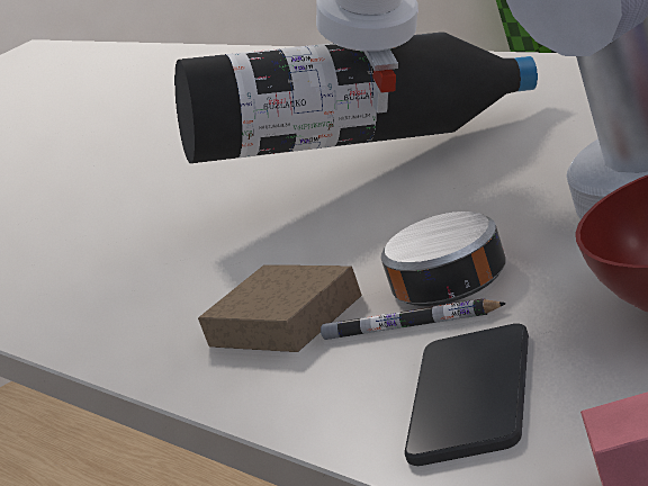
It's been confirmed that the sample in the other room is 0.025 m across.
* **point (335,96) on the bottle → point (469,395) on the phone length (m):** 0.428
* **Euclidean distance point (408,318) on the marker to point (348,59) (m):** 0.325
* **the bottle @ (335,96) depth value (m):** 1.327
